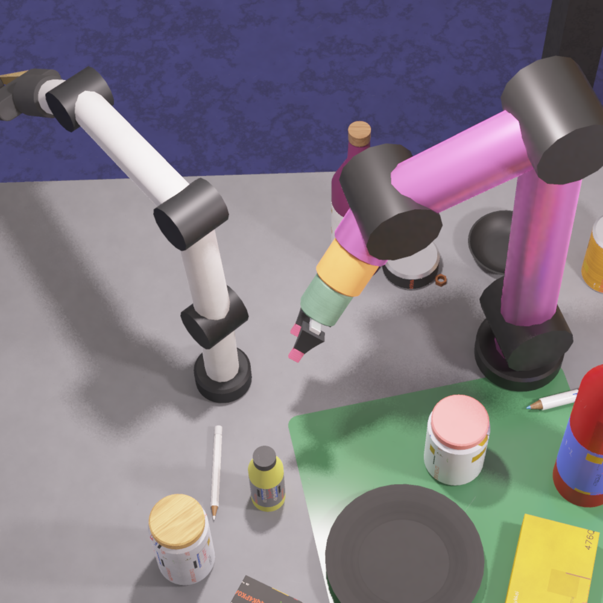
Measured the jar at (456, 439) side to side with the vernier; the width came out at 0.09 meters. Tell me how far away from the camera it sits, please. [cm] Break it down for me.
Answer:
Actual size ~ 9.0 cm (as stated)
Endpoints: (426, 433), (487, 446)
Size in the image = sqrt((487 - 426)**2 + (446 - 433)**2) = 62 px
Focal length ~ 1300 px
Depth = focal length * actual size / size in the image = 1300 * 9.0 / 62 = 188.7 cm
